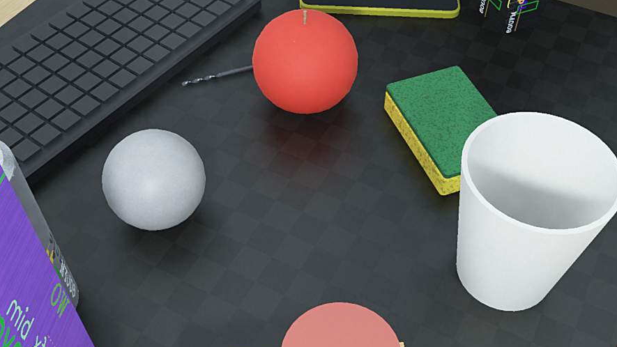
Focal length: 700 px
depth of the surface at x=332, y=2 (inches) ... 24.8
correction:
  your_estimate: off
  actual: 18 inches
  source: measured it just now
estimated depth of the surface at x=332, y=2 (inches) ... 18
